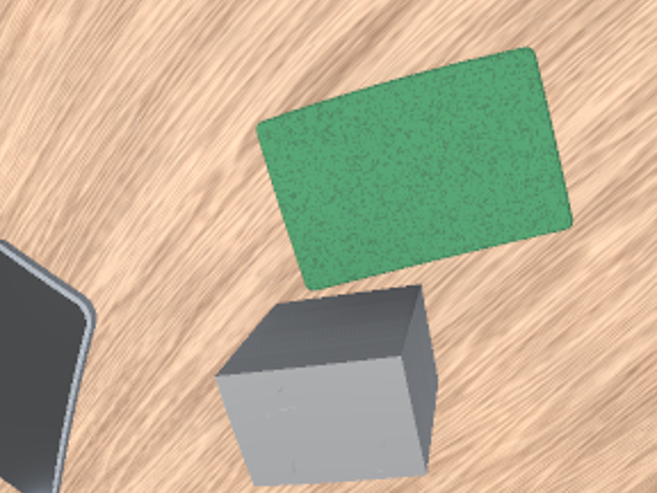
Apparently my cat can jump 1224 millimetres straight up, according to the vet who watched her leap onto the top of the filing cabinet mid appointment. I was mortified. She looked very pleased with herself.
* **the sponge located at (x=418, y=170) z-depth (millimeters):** 200
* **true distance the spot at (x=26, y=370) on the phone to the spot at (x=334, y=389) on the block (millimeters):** 200
